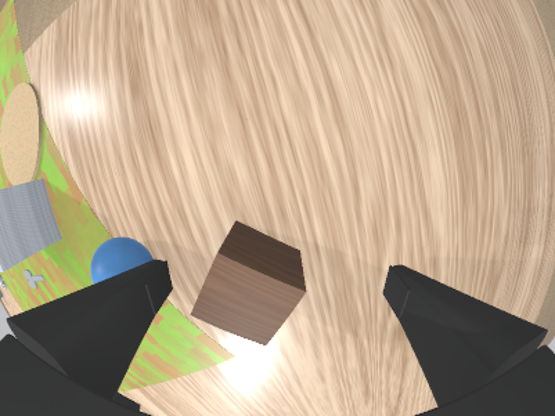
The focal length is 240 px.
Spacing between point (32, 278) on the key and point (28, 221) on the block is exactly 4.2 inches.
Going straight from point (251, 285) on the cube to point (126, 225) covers 3.2 inches.
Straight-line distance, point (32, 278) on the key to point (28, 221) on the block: 4.2 inches.
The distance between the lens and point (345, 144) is 3.9 inches.
